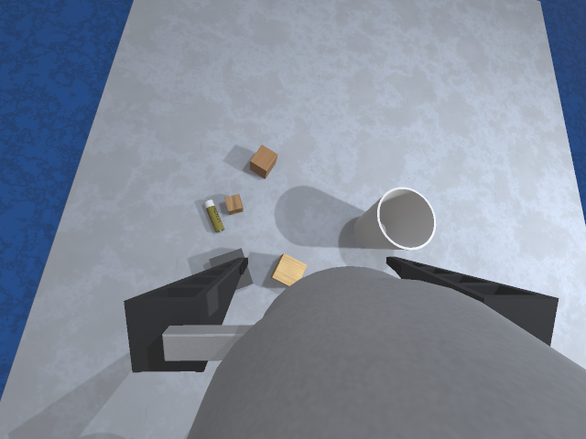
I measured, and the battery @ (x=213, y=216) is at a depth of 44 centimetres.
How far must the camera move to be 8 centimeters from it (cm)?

36 centimeters

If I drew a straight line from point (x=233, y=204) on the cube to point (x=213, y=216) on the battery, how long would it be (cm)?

4.1 centimeters

